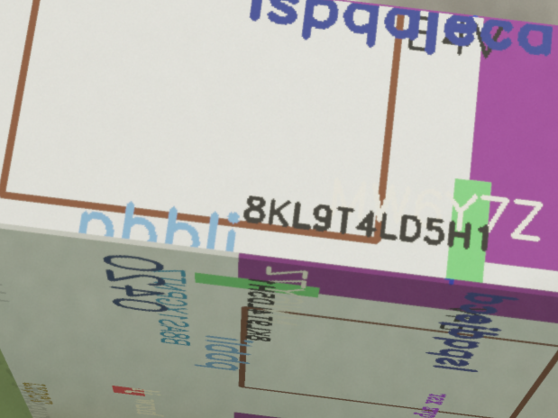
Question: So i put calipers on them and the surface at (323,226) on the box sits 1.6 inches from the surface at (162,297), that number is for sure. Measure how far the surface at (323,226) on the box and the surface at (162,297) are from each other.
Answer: 1.6 inches.

